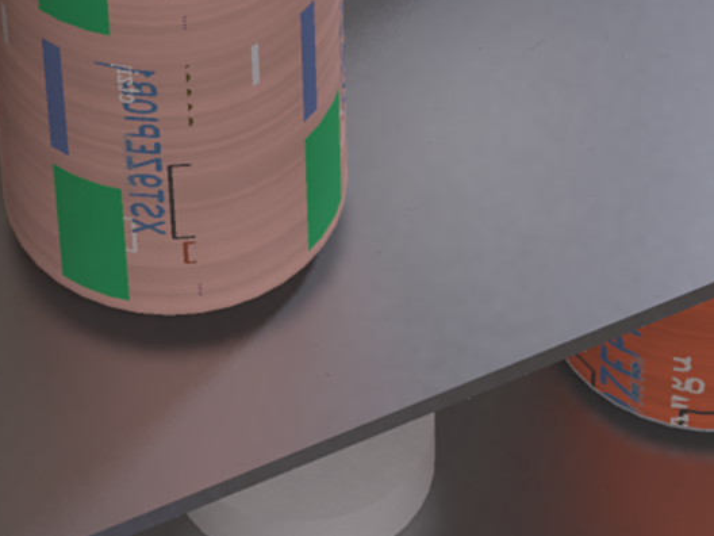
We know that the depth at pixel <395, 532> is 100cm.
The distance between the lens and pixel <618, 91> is 91cm.
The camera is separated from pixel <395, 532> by 100cm.
